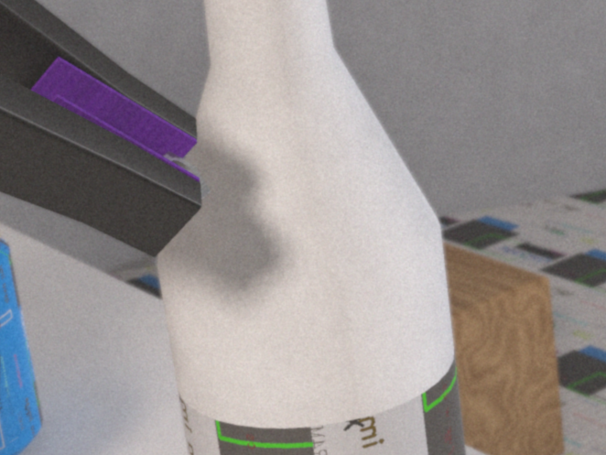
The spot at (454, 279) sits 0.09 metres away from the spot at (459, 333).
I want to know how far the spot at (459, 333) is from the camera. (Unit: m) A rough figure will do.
1.68

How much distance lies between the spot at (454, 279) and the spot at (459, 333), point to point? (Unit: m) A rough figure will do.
0.09

